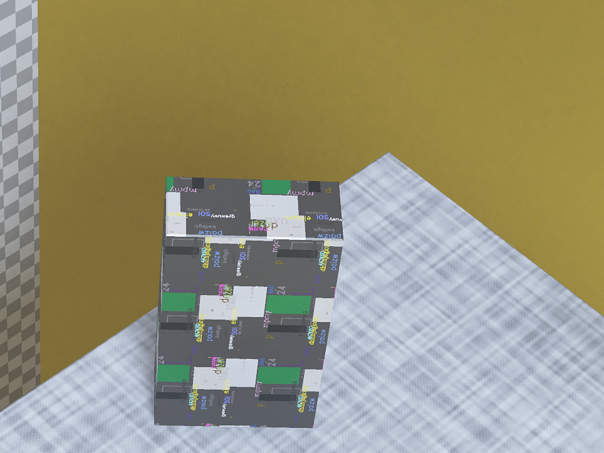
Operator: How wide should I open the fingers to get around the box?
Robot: 9 cm.
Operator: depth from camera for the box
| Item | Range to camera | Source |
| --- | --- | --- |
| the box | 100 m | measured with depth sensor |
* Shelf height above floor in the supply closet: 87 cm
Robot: I think there's been a mix-up: it looks like 102.7 cm, not 100 m.
